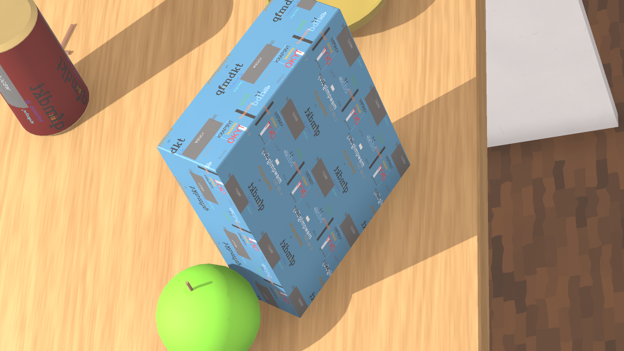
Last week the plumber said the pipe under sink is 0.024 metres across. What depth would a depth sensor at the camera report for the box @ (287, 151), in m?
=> Approximately 1.54 metres
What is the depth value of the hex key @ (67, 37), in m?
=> Approximately 1.89 metres
